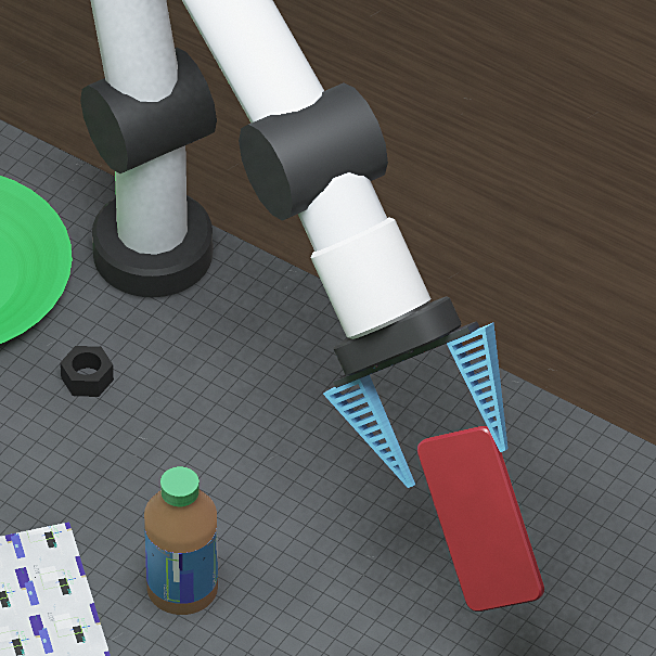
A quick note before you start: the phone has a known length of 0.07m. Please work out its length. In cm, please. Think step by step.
True size ≈ 7.0 cm (as stated)
No estimate is needed, so the answer is 7.0 cm.
